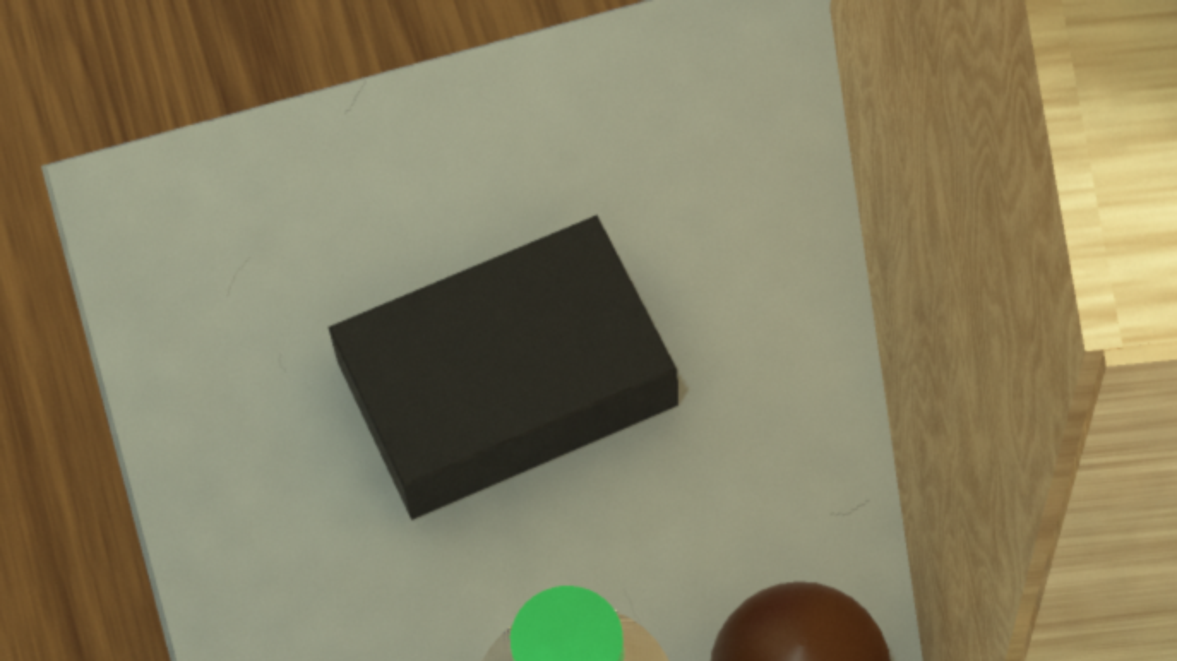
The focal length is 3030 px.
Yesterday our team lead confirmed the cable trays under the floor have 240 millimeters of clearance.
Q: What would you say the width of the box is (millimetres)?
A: 68 millimeters
